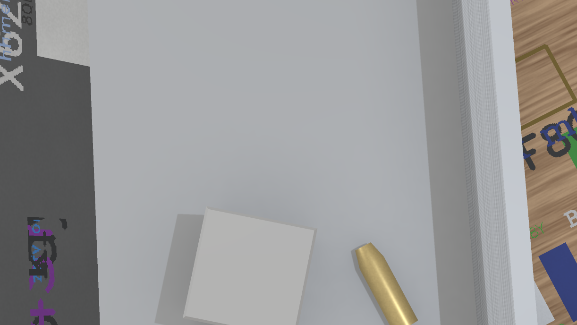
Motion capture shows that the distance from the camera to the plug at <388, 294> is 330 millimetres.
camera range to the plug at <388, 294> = 330 millimetres
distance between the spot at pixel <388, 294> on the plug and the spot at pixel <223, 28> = 94 millimetres
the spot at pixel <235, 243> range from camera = 309 millimetres
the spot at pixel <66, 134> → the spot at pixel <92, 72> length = 100 millimetres
